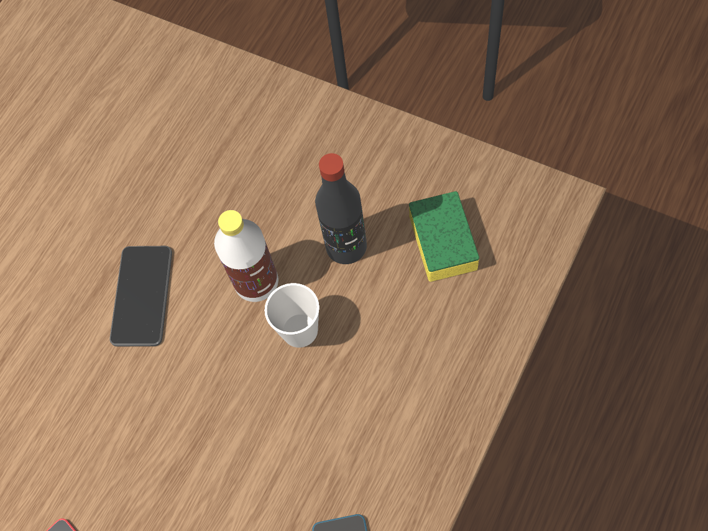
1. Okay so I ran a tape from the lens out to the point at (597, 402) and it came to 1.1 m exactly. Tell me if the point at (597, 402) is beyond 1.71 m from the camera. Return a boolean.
False
